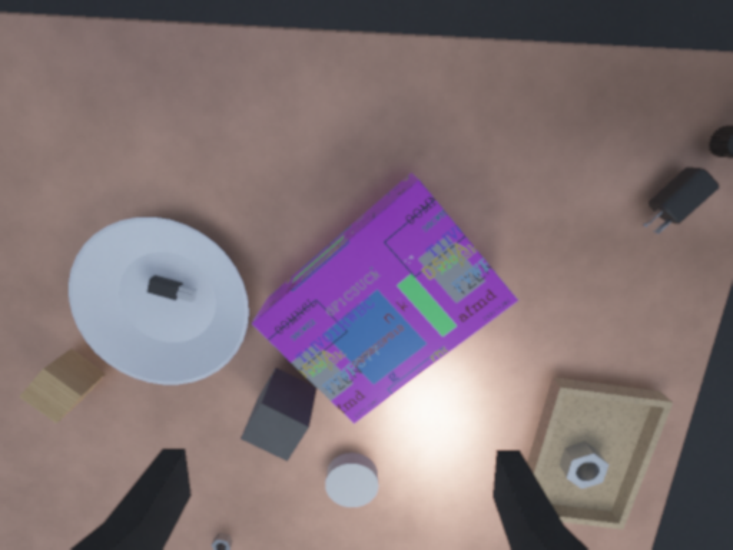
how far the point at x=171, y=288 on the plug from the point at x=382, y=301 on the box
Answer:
0.2 m.
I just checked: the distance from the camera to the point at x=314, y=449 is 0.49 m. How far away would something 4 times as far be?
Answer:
1.96 m.
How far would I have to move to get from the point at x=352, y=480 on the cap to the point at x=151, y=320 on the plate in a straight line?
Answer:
0.263 m.
